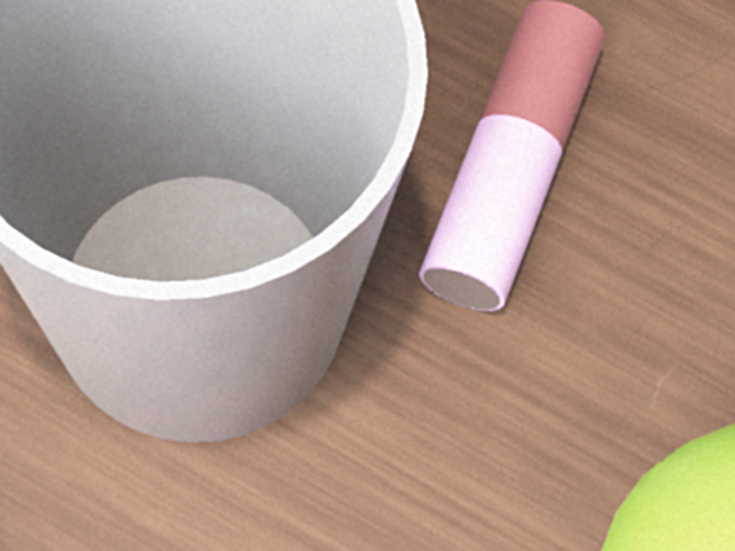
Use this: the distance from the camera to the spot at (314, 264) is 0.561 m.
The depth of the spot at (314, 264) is 0.561 m.
